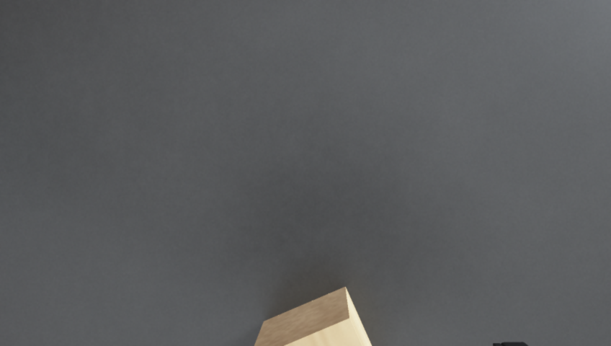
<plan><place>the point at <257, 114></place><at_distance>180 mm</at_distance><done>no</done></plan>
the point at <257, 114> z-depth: 160 mm
